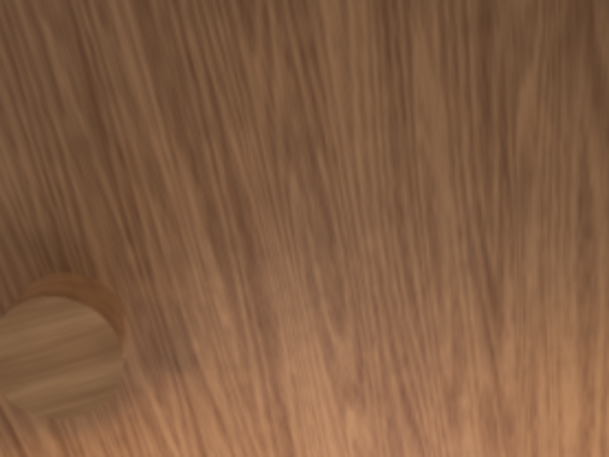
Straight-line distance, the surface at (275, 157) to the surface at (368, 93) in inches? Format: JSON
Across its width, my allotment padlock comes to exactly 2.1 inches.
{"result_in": 1.4}

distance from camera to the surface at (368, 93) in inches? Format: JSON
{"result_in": 7.3}

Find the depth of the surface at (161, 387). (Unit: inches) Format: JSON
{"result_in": 7.1}

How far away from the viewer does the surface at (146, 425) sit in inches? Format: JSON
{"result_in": 7.1}

